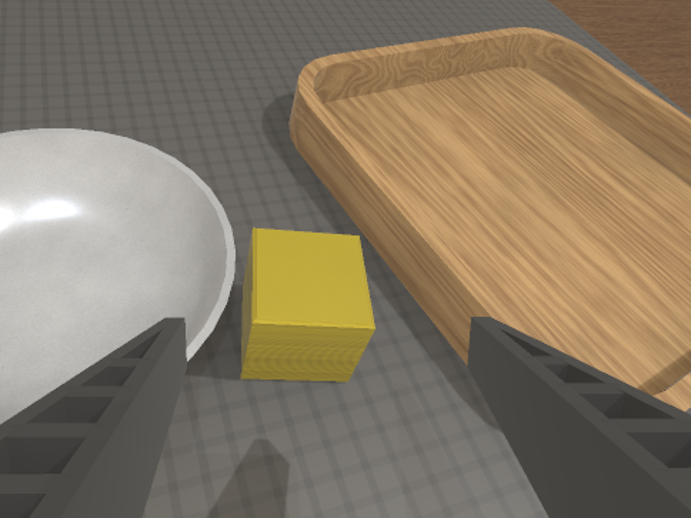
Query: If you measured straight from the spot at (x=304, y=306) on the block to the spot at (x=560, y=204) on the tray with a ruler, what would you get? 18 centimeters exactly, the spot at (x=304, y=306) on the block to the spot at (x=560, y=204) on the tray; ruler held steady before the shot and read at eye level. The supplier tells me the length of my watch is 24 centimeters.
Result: The stated value is 18 centimeters.
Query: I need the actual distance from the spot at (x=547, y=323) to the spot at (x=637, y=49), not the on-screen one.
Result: It comes to 260.9 centimeters.
